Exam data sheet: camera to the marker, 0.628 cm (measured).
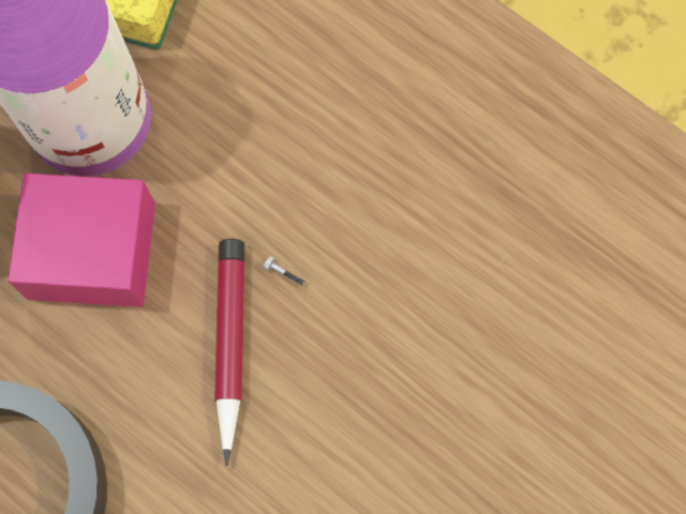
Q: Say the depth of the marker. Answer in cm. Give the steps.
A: 0.628 cm can't be right, so I'll go by the picture.
Real size ≈ 1.3 cm
Endpoints: (215, 351), (242, 352)
Size in the image = √((242 − 215)² + (352 − 351)²) = 27 px
Focal length ≈ 1320 px
Depth = focal length × real size ÷ size in the image = 1320 × 1.3 ÷ 27 = 63.6 cm
